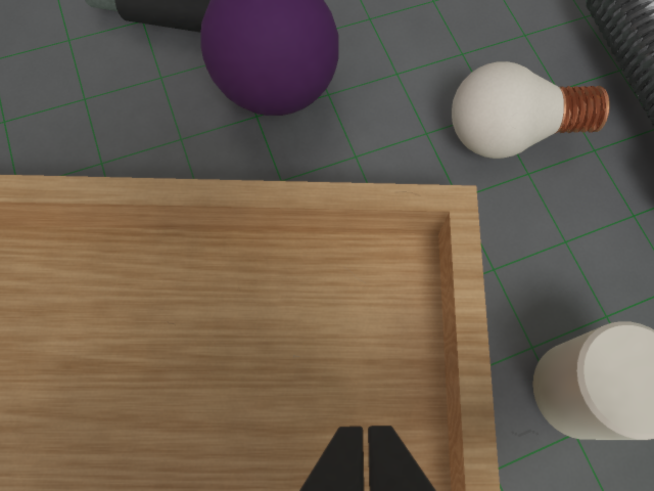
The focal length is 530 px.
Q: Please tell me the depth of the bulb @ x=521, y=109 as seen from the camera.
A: 0.143 m
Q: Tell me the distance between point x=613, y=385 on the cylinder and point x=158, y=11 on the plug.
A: 0.17 m
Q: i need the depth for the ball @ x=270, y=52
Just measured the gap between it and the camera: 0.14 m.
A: 0.14 m
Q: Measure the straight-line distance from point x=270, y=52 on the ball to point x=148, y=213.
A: 0.053 m
